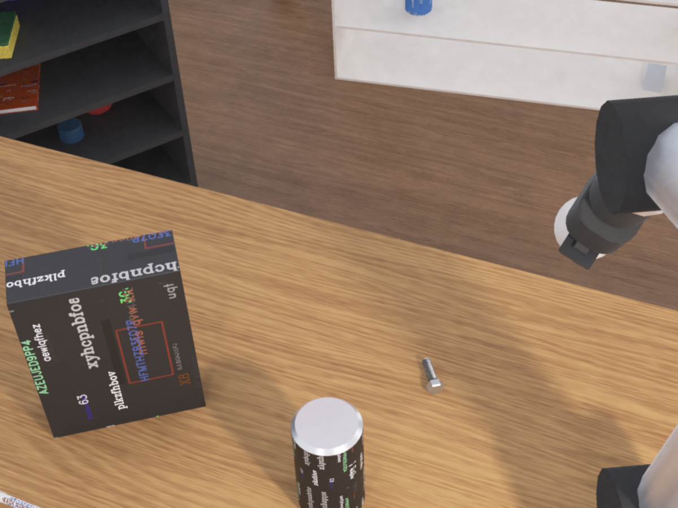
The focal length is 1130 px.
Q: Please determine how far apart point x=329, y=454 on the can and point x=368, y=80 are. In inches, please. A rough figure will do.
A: A string stretched from point x=329, y=454 on the can to point x=368, y=80 would measure 76 inches.
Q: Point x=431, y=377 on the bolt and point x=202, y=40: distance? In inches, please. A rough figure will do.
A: Going straight from point x=431, y=377 on the bolt to point x=202, y=40 covers 78 inches.
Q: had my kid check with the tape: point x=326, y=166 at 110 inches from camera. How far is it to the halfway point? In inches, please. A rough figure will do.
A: Going by the figure you gave, it's 55 inches.
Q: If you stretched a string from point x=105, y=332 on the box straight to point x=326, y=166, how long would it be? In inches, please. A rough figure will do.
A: The 3D distance between point x=105, y=332 on the box and point x=326, y=166 comes to 66 inches.
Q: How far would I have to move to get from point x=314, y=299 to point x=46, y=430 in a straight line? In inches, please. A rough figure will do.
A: As the crow flies, point x=314, y=299 to point x=46, y=430 is 14 inches.
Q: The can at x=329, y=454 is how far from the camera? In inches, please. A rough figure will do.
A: The can at x=329, y=454 is at a depth of 42 inches.
